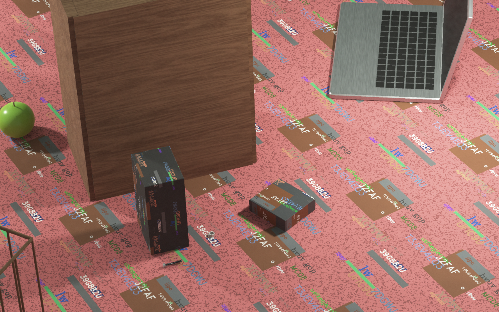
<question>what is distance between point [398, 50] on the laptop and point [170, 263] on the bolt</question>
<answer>~0.73 m</answer>
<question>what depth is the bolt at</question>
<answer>~2.71 m</answer>
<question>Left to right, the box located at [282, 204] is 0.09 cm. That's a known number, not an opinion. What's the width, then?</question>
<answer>Roughly 0.09 m. The 0.09 cm figure must have the wrong number or unit.</answer>
